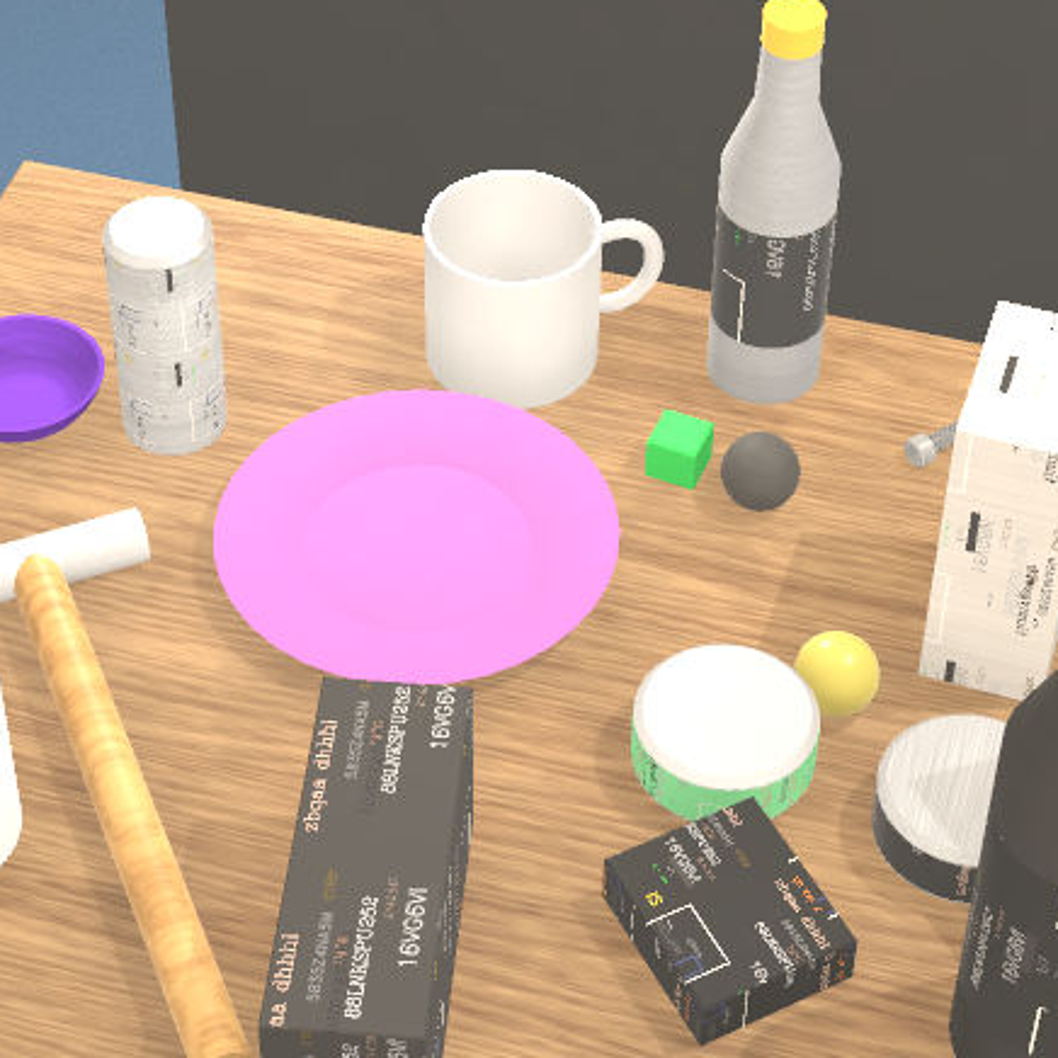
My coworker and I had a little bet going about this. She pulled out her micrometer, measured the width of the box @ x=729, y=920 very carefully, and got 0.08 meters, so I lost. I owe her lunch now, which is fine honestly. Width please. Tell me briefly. 0.08 meters wide.
